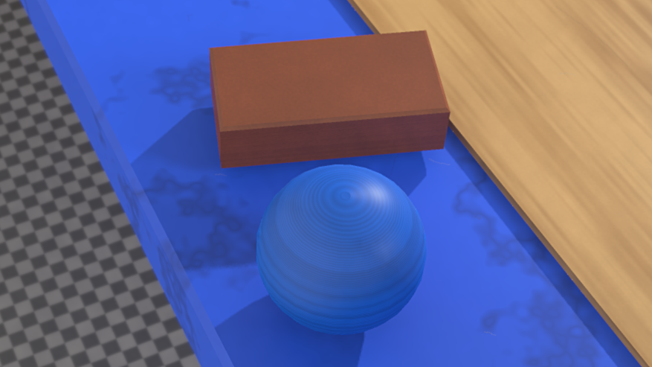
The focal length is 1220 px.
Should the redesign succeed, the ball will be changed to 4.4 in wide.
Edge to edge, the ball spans 1.5 in.
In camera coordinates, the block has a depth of 12.5 in.
